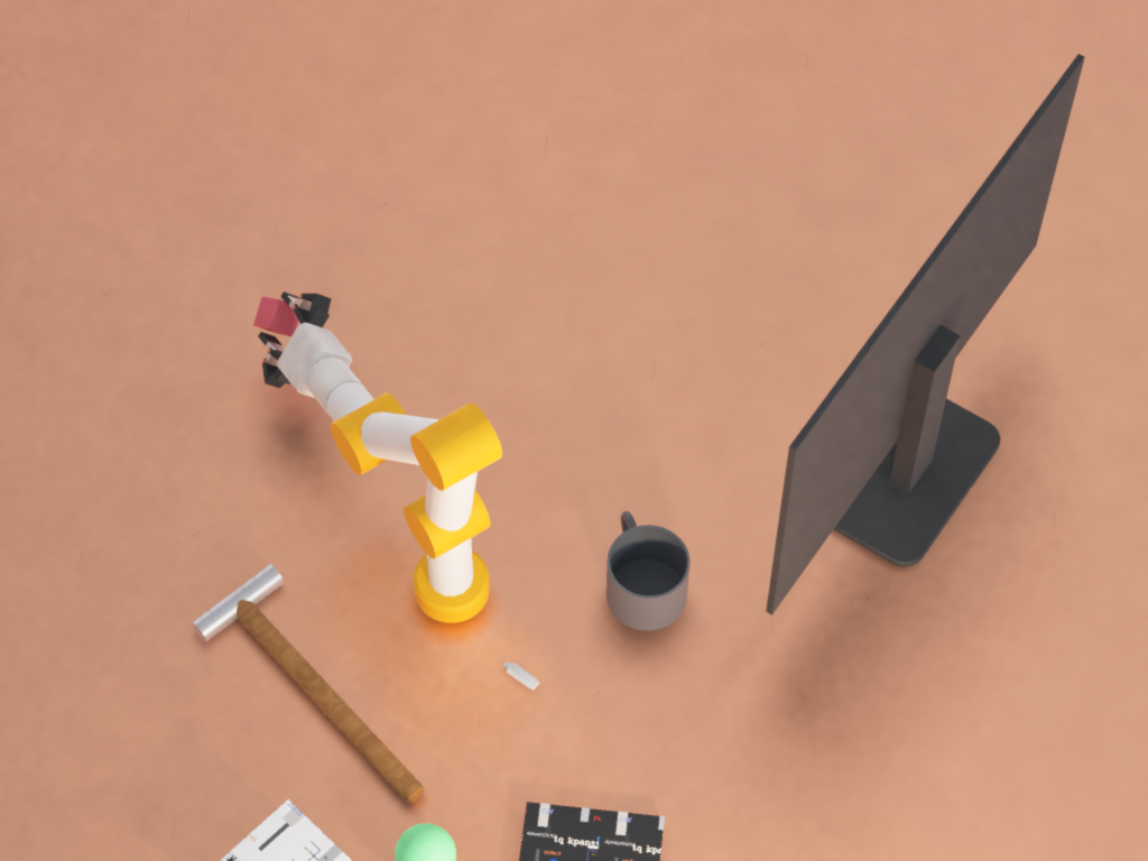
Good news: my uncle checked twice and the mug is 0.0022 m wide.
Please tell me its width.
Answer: I think there's been a mix-up: it looks like 0.09 m, not 0.0022 m.
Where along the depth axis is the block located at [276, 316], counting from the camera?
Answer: 3.29 m.
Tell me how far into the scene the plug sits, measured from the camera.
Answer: 3.18 m.
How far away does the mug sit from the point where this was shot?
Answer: 3.25 m.
